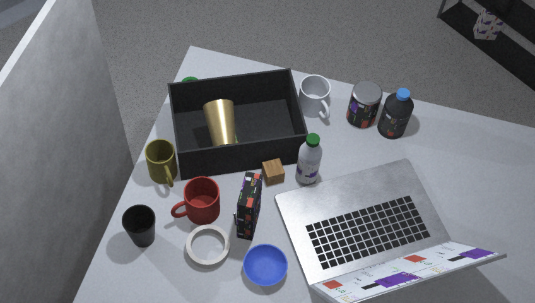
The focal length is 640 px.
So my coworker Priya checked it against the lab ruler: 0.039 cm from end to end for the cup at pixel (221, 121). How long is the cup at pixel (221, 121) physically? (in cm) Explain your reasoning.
0.039 cm can't be right, so I'll go by the picture.
Distance from the camera ≈ 145.8 cm
Edges: (217, 99), (223, 144)
Size in pixels = √((223 - 217)² + (144 - 99)²) = 45 px
Real size = distance from the camera · size in pixels / focal length = 145.8 · 45 / 640 = 10.3 cm
